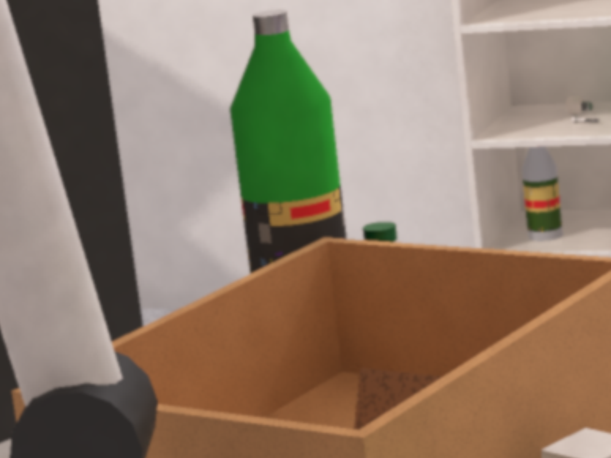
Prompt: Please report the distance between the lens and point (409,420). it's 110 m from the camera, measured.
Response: It looks closer to 1.41 m, so I'd double-check that 110 m.

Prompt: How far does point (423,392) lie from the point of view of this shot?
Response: 1.44 m.

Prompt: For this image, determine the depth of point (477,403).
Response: 1.48 m.

